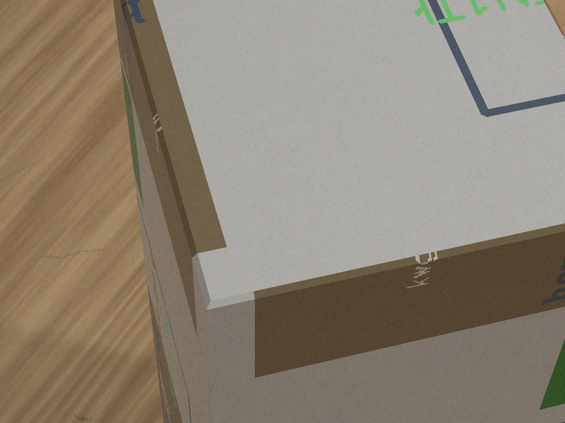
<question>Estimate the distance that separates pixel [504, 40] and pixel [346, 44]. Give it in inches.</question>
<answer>1 inch</answer>
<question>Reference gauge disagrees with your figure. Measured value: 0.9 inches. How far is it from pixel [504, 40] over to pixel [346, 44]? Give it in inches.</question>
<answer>0.9 inches</answer>
